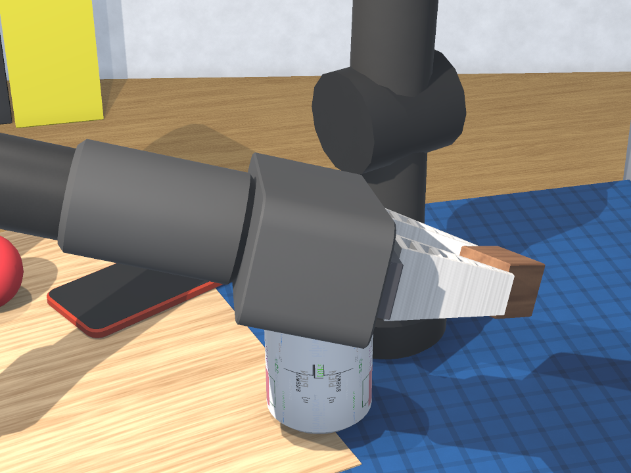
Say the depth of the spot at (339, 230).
48.1 centimetres, roughly.
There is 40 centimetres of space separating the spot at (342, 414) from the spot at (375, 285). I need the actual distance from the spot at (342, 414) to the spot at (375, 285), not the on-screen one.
It comes to 40 centimetres.
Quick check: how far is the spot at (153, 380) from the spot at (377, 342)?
It comes to 17.9 centimetres.
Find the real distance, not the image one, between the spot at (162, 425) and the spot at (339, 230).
45.5 centimetres
